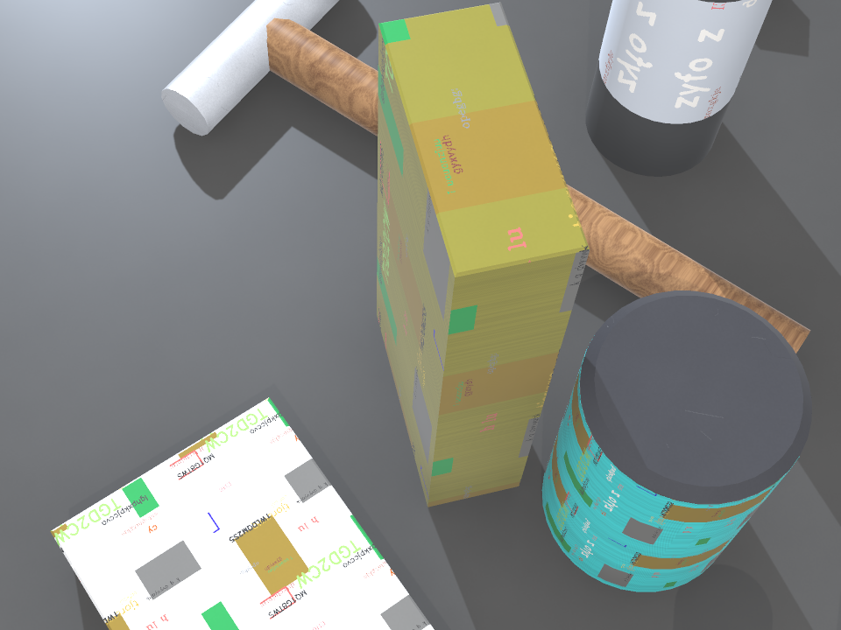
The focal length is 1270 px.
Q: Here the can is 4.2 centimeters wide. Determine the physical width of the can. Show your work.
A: Real size = 4.2 cm, as given
There's nothing to calculate: the width is 4.2 cm.
